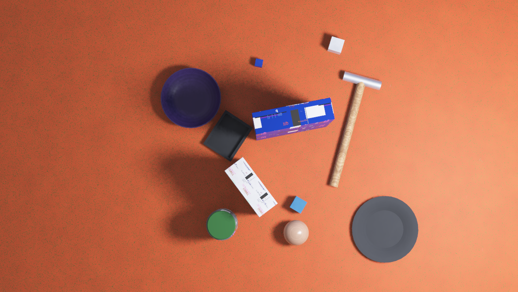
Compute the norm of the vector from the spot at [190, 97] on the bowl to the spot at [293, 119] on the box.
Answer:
Estimated: 0.42 metres.
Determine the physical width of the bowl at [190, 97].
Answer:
Just about 0.17 metres.
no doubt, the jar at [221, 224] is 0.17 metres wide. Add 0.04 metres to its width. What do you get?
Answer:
It works out to 0.21 metres.
